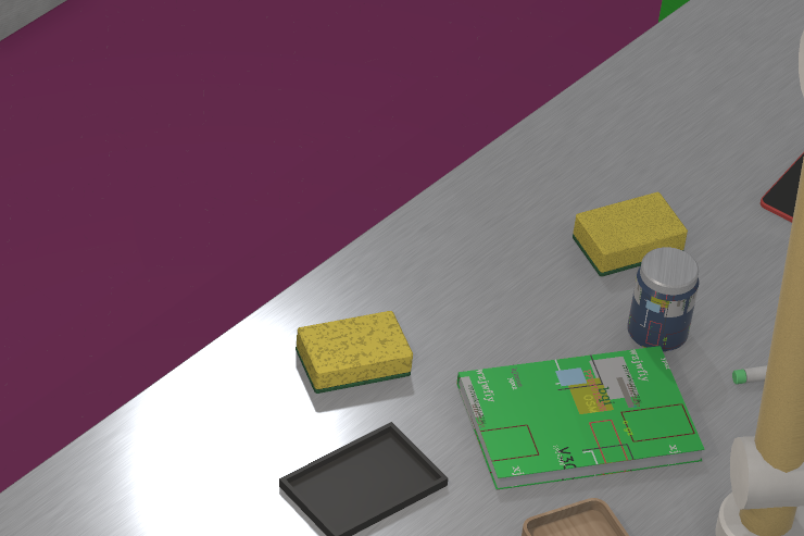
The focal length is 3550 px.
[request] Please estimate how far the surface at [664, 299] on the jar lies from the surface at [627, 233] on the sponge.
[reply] 0.16 m
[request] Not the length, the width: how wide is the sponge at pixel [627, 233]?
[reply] 0.08 m
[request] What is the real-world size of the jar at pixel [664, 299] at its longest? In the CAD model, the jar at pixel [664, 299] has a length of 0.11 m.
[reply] 0.11 m
